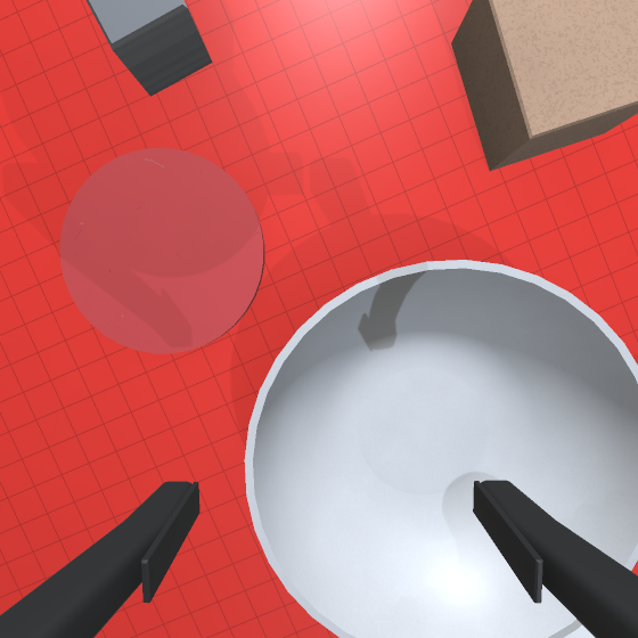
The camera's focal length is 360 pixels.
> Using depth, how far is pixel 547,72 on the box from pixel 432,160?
Roughly 50 millimeters.
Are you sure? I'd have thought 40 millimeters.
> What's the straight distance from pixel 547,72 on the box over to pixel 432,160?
Roughly 50 millimeters.
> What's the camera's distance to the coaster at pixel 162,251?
Roughly 165 millimeters.
